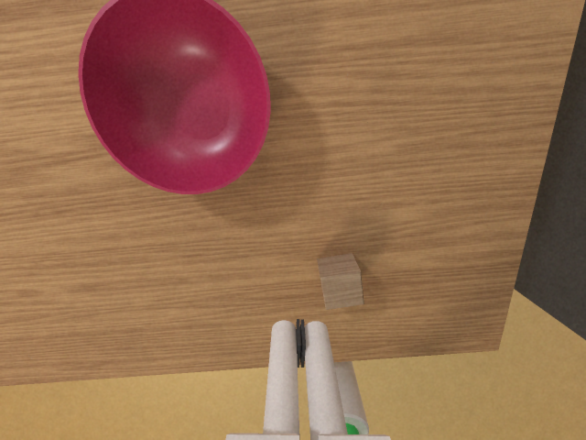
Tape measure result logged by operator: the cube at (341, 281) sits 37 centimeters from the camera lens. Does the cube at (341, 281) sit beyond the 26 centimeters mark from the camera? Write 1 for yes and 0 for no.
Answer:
1
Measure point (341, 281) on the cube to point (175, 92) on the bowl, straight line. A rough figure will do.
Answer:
35 centimeters
